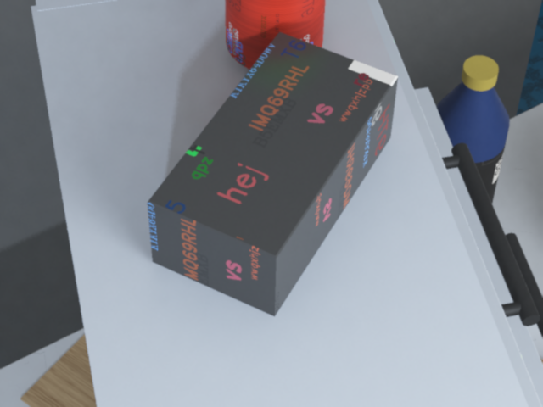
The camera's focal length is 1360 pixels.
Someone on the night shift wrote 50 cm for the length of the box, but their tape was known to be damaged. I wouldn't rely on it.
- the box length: 15 cm
